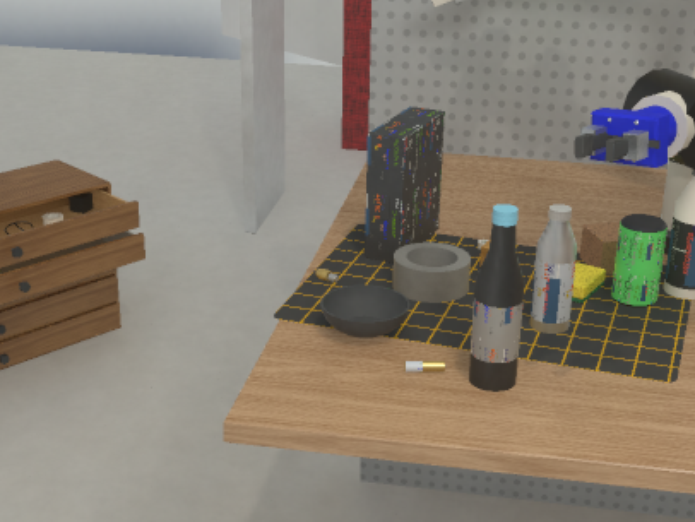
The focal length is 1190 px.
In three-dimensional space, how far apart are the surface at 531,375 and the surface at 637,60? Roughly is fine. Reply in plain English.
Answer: Straight-line distance, the surface at 531,375 to the surface at 637,60: 0.9 m.
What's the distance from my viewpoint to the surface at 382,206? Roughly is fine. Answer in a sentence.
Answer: The scene depth at the surface at 382,206 is 1.8 m.
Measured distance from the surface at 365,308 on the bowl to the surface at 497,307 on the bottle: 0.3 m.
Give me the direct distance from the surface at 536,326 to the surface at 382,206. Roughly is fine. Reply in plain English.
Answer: Straight-line distance, the surface at 536,326 to the surface at 382,206: 0.3 m.
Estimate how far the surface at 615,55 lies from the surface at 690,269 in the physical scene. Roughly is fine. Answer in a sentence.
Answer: A straight line from the surface at 690,269 to the surface at 615,55 would be 0.7 m long.
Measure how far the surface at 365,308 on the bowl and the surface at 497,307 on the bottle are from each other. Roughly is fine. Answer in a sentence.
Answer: The direct distance between the surface at 365,308 on the bowl and the surface at 497,307 on the bottle works out to 0.3 m.
